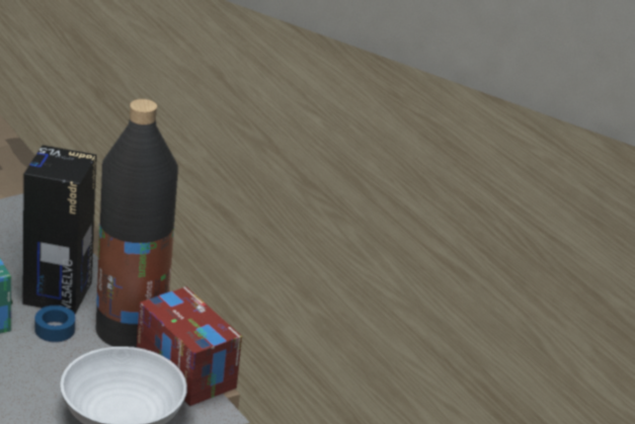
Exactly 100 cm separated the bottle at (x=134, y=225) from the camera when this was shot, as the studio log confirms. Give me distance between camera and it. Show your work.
Distance = 100.0 cm (from the question)
So the depth is 100.0 cm.
